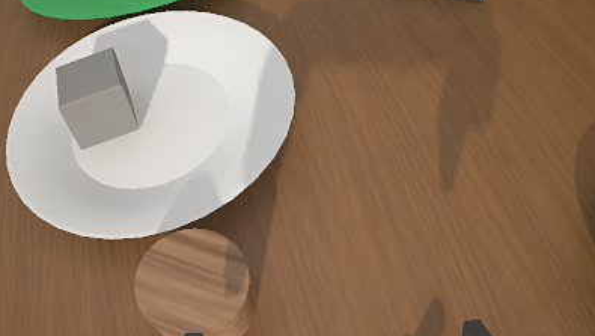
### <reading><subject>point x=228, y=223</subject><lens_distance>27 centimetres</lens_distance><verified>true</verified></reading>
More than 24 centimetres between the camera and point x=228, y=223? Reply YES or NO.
YES.

